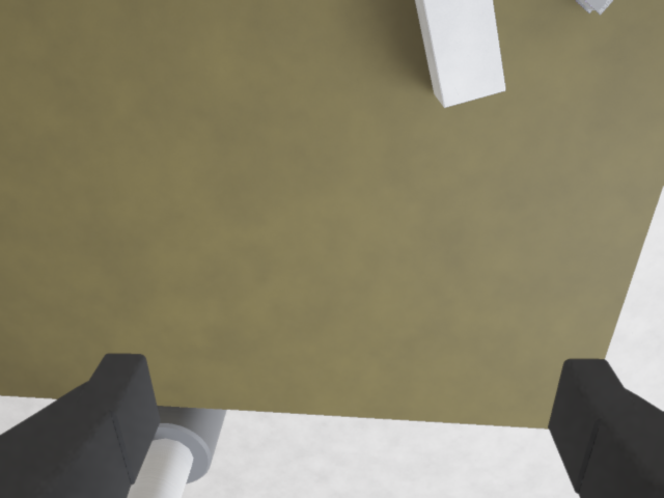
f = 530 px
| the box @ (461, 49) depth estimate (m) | 0.345 |
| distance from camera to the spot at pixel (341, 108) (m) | 0.415 |
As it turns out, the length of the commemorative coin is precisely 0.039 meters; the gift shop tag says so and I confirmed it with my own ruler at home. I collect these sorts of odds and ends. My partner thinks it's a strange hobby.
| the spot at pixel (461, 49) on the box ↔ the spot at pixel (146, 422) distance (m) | 0.316 |
